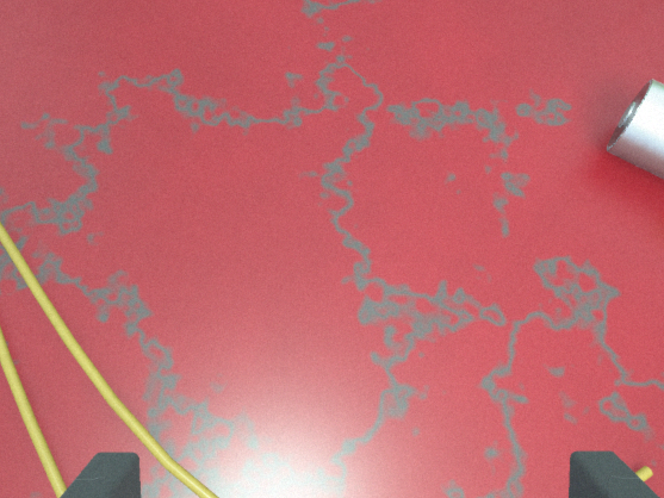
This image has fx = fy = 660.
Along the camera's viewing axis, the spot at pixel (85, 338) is 240 millimetres out.
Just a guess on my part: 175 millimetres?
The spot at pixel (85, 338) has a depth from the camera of 240 millimetres.
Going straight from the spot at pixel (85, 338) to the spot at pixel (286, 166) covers 105 millimetres.
